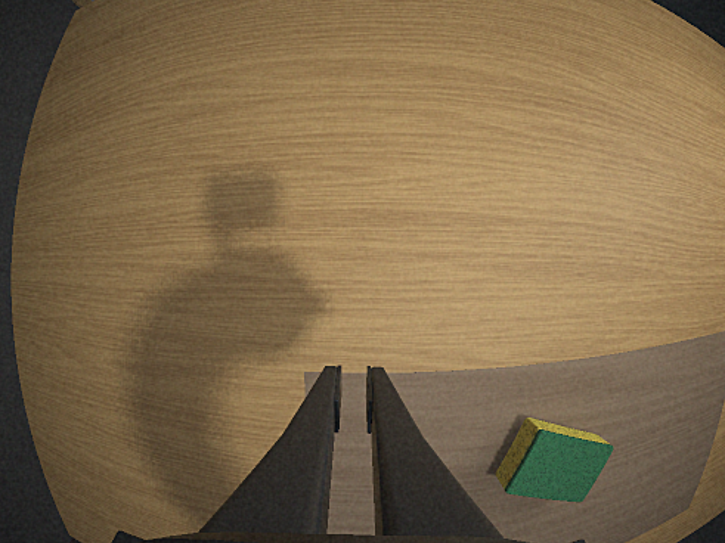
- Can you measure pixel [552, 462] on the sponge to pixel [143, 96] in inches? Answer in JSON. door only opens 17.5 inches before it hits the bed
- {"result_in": 21.8}
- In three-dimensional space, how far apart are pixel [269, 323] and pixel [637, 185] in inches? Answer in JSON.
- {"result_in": 15.6}
